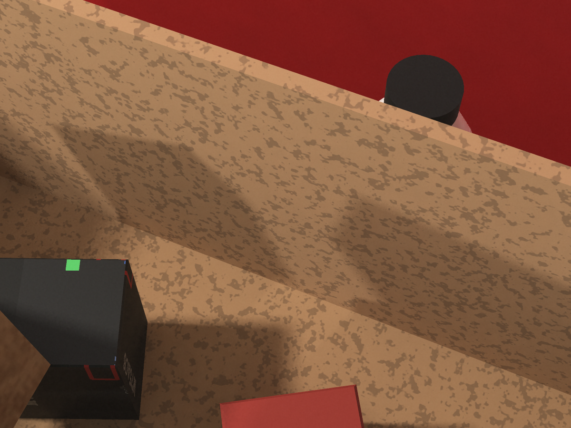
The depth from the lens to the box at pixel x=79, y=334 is 42.2 cm.
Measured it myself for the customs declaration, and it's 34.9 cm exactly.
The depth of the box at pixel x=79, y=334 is 34.9 cm.
